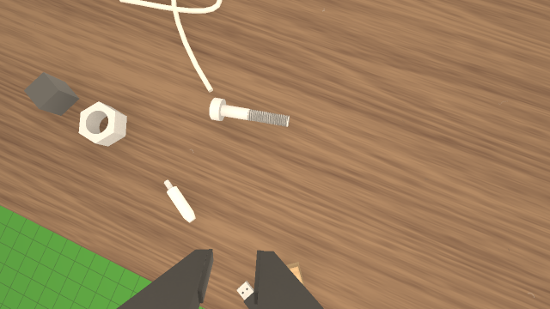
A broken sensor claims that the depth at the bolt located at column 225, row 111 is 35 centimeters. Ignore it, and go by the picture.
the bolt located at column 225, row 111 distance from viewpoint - 29 centimeters
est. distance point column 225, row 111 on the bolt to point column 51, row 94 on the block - 18 centimeters
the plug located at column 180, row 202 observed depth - 29 centimeters
